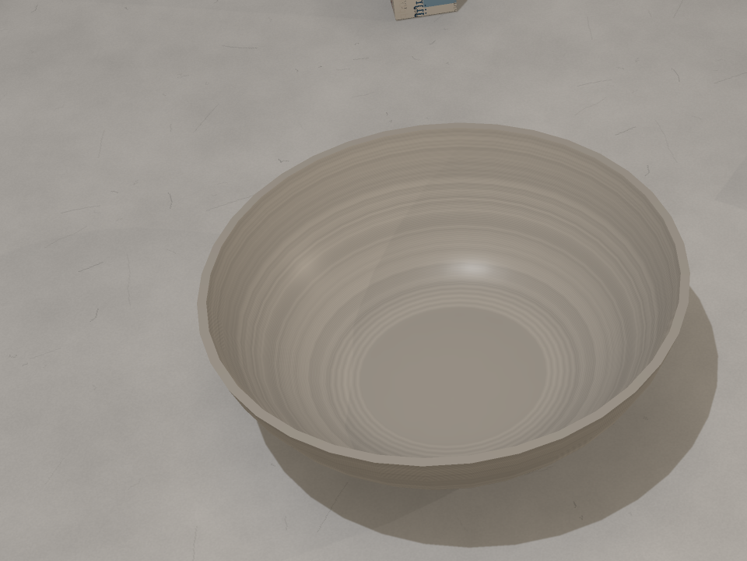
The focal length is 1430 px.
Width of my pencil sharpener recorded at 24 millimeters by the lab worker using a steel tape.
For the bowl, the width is 156 millimeters.
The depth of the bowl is 525 millimeters.
